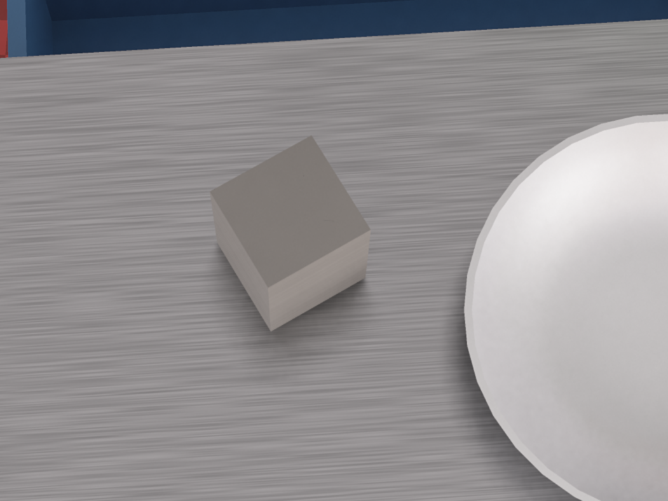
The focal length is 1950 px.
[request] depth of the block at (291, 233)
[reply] 721 mm
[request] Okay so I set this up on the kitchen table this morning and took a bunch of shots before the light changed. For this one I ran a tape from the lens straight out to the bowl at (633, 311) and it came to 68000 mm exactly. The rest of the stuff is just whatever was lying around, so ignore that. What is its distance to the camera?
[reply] About 777 mm, going by the photo. Is 68000 mm a typo?
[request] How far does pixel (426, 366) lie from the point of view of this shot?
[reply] 774 mm
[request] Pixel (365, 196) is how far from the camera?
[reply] 794 mm
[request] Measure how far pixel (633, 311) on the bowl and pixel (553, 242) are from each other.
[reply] 42 mm
